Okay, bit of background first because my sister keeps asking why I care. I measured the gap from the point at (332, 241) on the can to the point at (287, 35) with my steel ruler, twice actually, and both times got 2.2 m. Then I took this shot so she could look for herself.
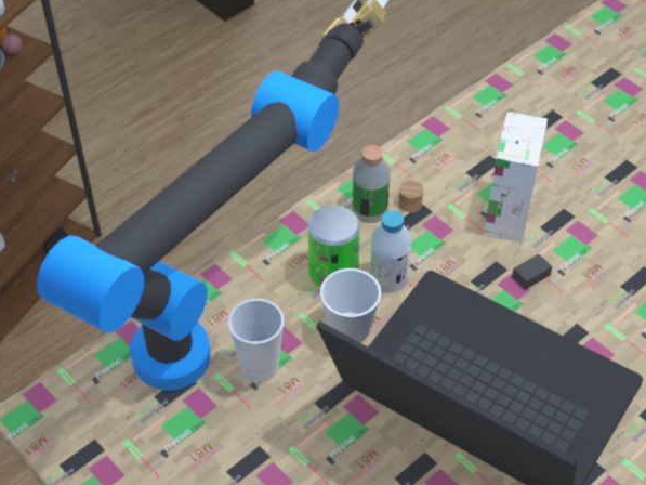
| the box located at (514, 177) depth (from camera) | 1.9 m |
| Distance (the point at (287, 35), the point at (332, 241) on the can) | 2.2 m |
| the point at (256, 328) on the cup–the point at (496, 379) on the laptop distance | 0.4 m |
